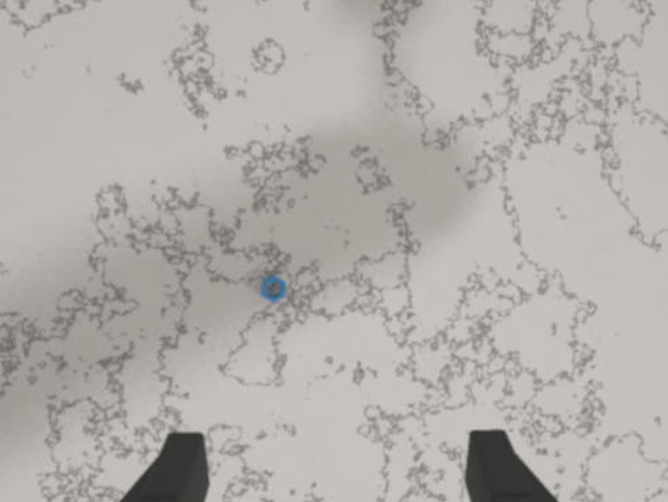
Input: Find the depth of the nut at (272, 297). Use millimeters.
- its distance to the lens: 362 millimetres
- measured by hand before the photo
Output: 362 millimetres.
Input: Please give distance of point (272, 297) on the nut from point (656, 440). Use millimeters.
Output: 342 millimetres.
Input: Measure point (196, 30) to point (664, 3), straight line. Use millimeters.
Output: 353 millimetres.
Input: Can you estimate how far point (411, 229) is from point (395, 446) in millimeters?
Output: 165 millimetres.
